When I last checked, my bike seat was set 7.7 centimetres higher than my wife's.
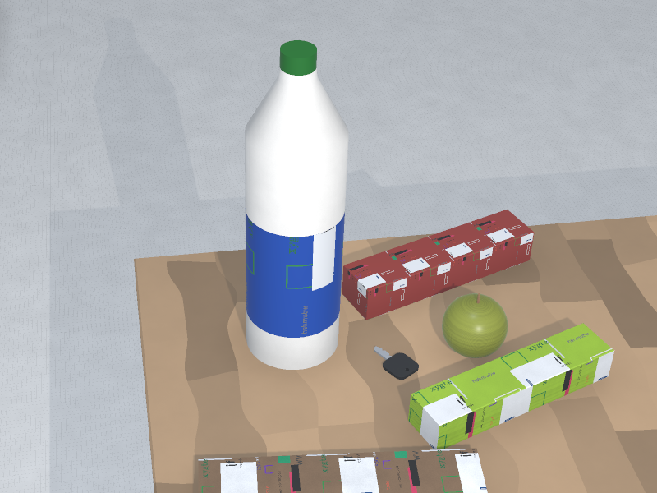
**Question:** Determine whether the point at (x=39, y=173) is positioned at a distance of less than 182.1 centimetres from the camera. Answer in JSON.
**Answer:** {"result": false}

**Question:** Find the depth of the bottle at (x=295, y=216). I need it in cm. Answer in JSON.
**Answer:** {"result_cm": 102.5}

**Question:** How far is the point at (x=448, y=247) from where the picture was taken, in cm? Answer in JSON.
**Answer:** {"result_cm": 122.6}

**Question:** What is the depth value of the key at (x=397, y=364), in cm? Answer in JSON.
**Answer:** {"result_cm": 113.9}

